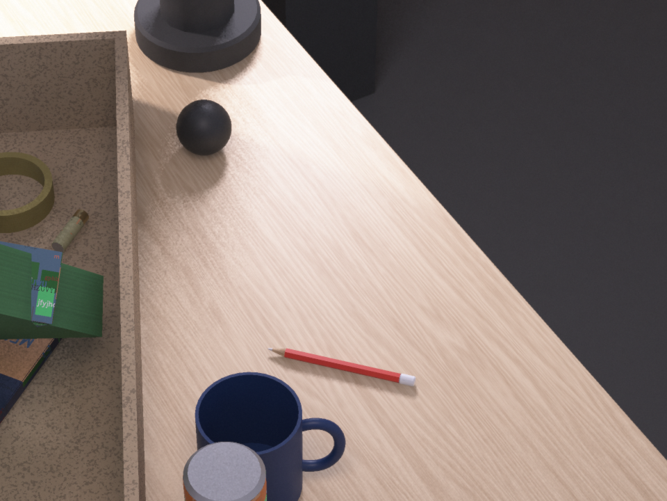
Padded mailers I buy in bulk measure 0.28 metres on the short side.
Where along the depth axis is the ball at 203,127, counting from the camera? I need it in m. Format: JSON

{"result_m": 1.86}

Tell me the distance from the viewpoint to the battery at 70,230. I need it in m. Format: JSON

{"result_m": 1.8}

